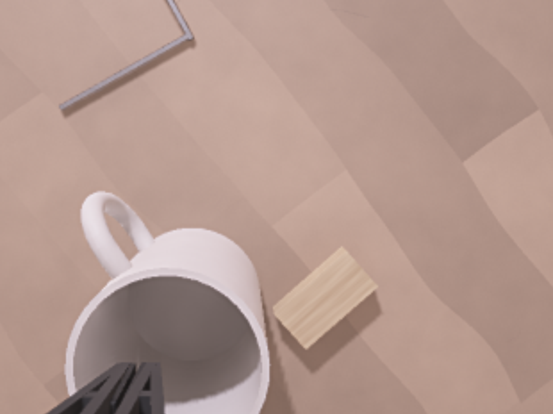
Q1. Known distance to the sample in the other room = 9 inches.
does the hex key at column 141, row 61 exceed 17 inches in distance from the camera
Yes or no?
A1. no

